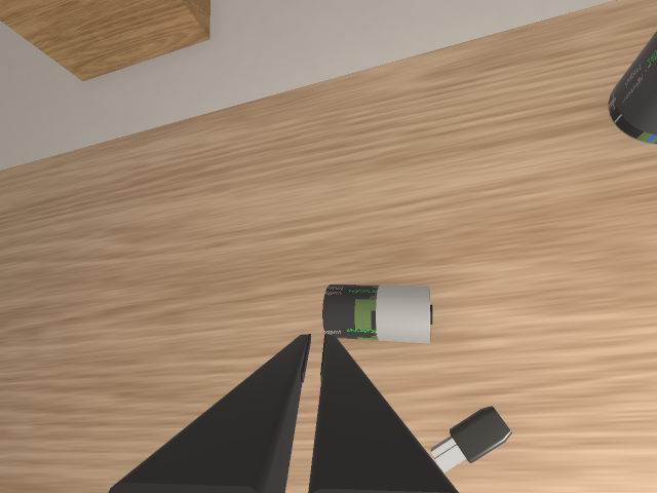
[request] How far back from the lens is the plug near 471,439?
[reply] 19 cm
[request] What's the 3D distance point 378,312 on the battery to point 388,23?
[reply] 124.4 cm
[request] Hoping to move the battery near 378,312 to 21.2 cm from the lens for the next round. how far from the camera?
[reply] 19.8 cm
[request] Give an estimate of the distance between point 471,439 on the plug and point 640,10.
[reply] 29.1 cm
